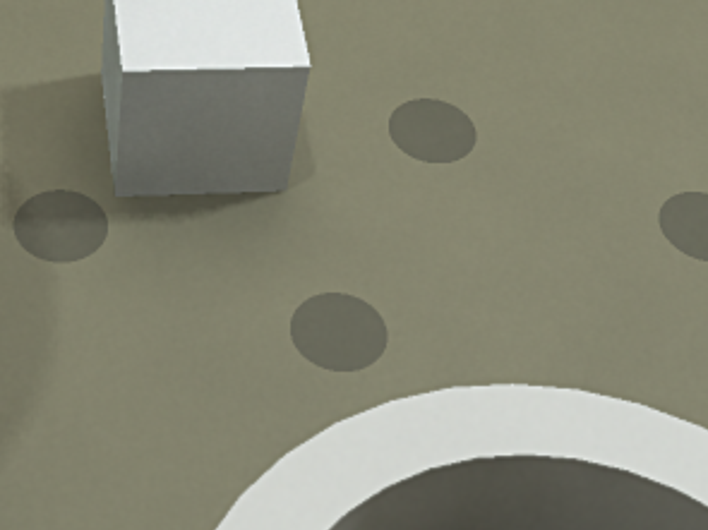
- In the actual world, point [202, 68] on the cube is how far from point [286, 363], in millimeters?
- 46 mm
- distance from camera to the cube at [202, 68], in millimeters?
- 239 mm
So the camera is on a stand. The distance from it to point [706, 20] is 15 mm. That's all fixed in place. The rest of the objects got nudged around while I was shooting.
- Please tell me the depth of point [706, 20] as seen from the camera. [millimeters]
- It looks closer to 307 mm, so I'd double-check that 15 mm.
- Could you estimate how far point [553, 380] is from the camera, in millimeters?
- 249 mm
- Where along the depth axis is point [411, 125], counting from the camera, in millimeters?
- 279 mm
